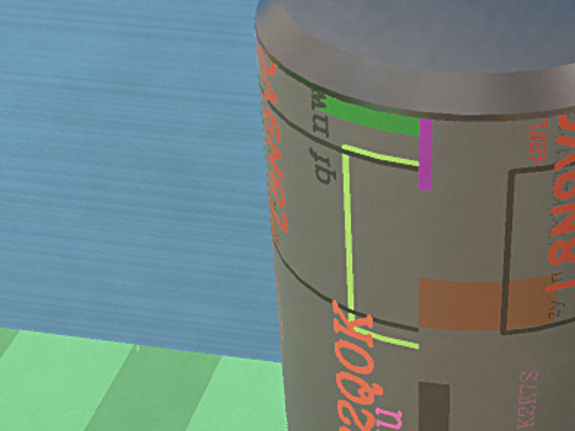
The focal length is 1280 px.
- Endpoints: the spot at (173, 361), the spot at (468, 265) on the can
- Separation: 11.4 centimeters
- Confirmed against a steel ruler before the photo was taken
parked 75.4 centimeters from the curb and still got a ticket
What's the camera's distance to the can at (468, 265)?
About 14 centimeters
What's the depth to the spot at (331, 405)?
About 16.2 centimeters
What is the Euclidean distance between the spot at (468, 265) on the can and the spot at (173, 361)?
11.4 centimeters
